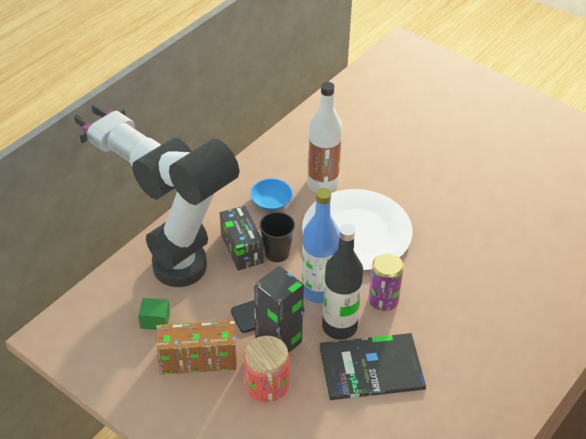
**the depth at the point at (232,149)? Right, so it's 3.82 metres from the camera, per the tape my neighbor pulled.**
3.82 metres

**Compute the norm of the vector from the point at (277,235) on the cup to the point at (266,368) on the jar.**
0.59 metres

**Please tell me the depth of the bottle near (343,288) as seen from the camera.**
2.7 metres

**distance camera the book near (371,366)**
2.79 metres

